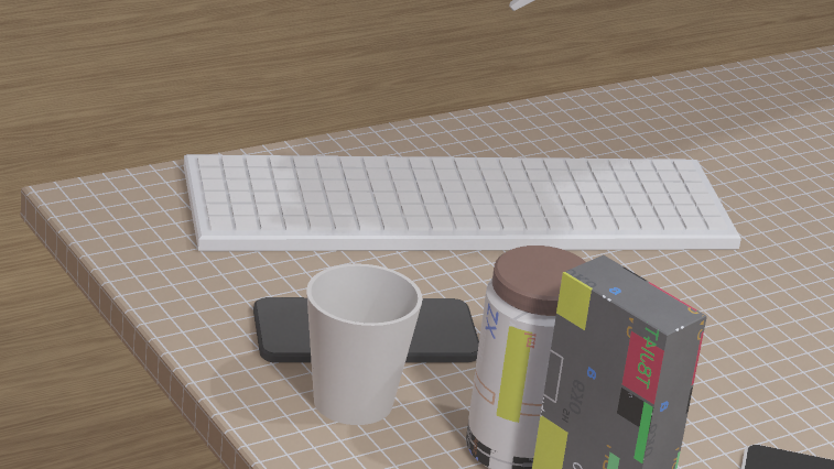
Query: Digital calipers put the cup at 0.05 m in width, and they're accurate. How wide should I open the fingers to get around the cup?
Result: 0.05 m
